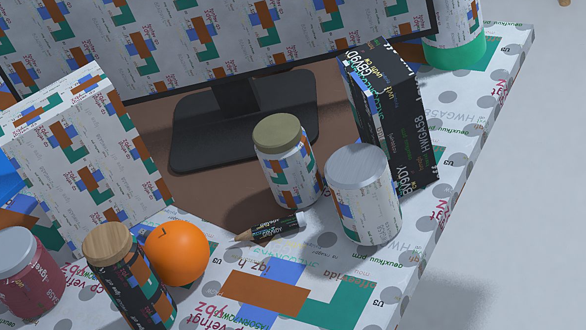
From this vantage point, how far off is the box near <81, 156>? 1106 millimeters.
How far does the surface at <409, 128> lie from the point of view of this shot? 1048 millimeters.
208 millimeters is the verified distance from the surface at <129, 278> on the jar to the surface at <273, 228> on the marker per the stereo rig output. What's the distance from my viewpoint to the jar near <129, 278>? 985 millimeters.
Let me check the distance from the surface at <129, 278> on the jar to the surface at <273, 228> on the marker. 208 millimeters.
